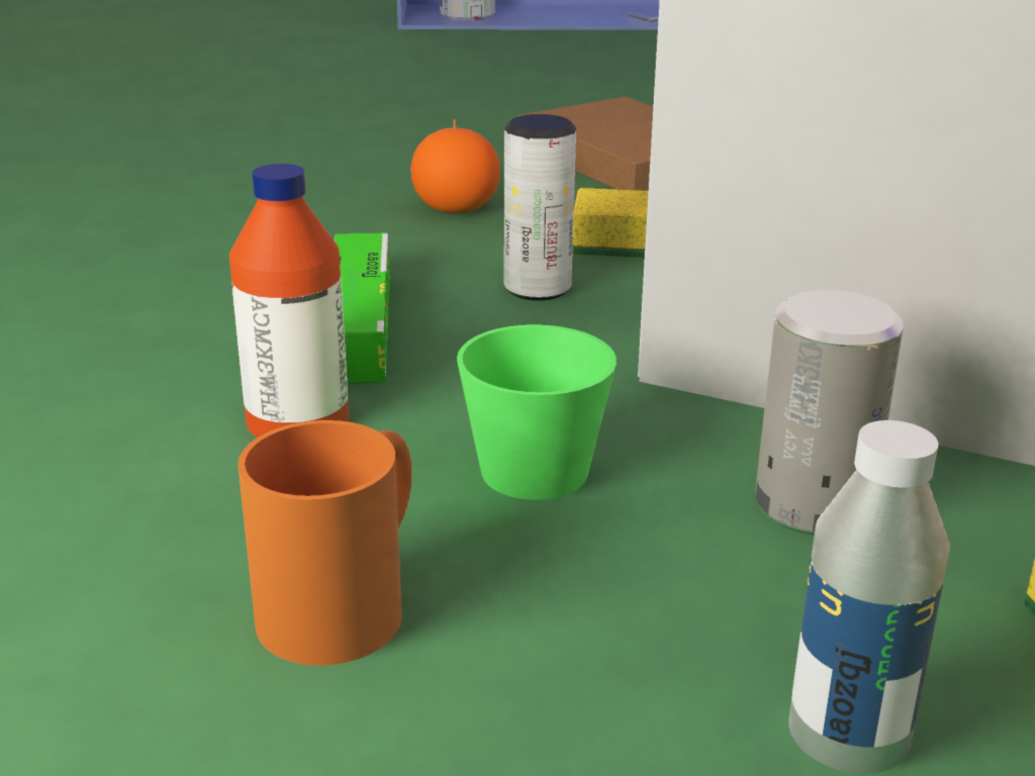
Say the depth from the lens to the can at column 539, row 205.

95 cm

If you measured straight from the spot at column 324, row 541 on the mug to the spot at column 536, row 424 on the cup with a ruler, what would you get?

16.8 cm

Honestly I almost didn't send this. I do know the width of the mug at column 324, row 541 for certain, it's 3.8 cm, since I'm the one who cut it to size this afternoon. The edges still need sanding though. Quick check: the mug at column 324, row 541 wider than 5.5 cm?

no

